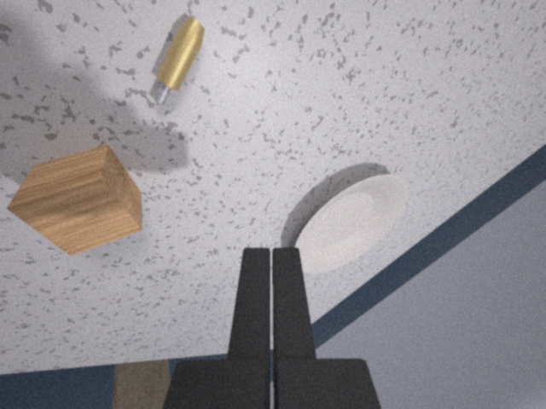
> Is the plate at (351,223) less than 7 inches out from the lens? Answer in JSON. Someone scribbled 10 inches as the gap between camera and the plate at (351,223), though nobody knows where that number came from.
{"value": false}
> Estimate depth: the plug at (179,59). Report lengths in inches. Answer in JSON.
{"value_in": 4}
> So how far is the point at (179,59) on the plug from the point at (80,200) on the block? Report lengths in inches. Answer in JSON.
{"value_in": 3}
